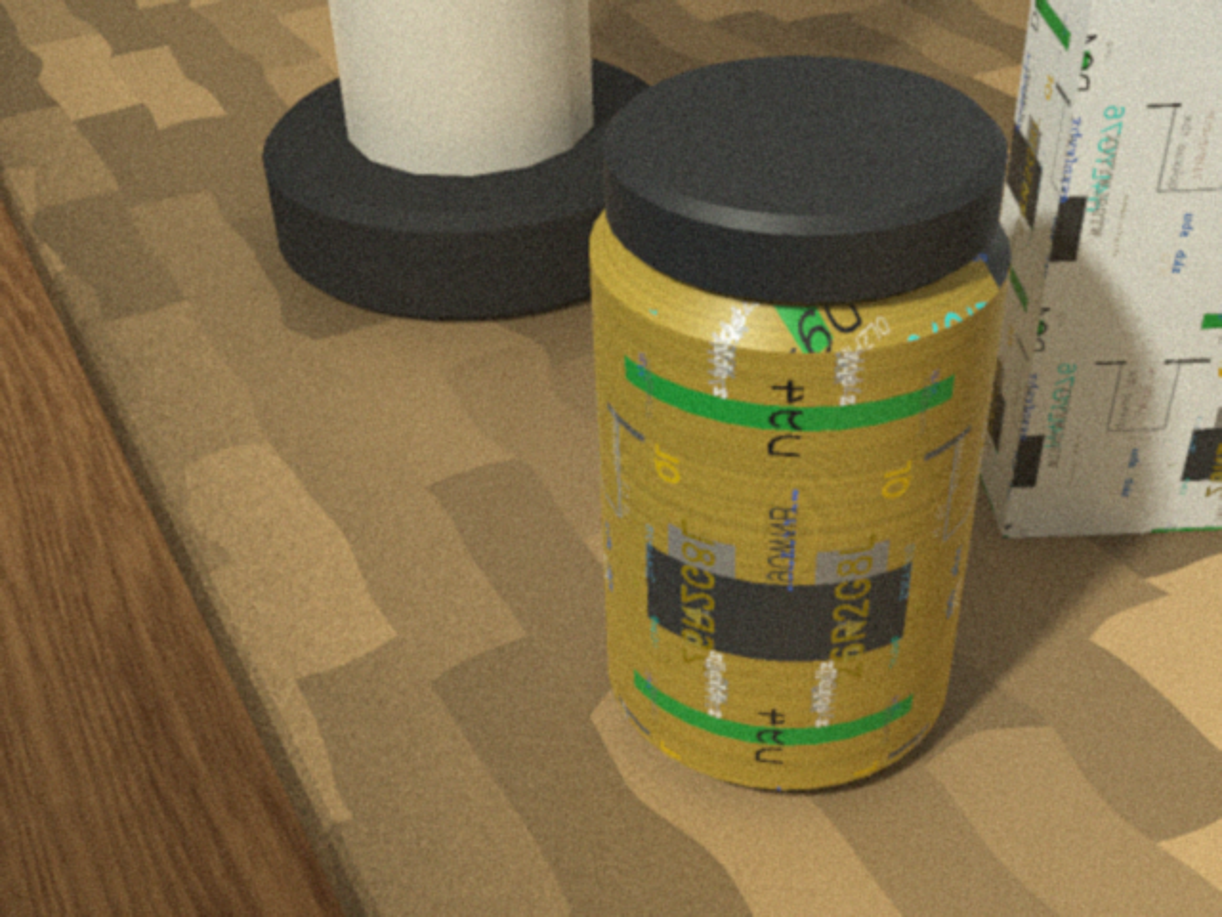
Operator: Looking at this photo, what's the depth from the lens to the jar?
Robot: ~22.3 centimetres.
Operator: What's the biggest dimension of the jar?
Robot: ~13.2 centimetres.
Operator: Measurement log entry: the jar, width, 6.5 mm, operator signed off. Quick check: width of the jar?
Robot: 6.5 mm can't be right. It looks like about 6.5 centimetres.
